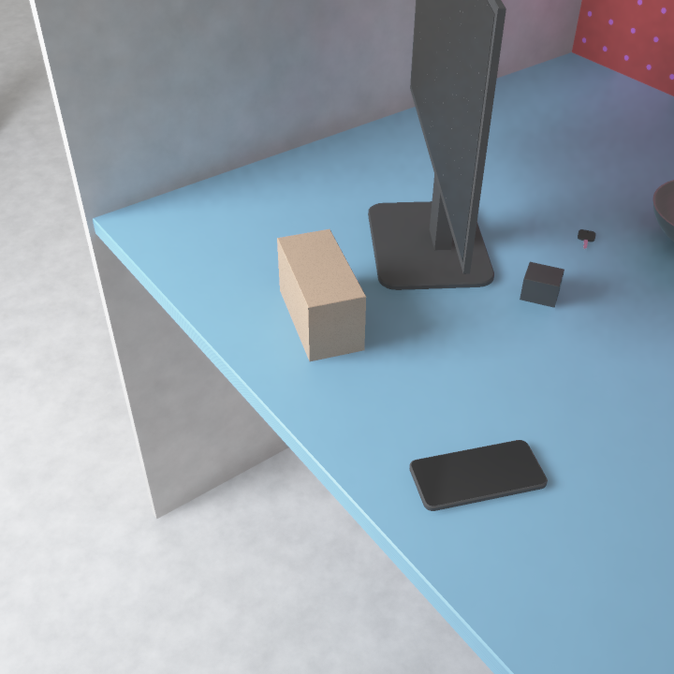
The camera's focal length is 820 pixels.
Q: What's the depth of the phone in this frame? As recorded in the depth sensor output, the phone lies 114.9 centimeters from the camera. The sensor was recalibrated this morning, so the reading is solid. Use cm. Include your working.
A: Depth ~ 114.9 cm (given)
There's nothing to calculate: the depth is 114.9 cm.
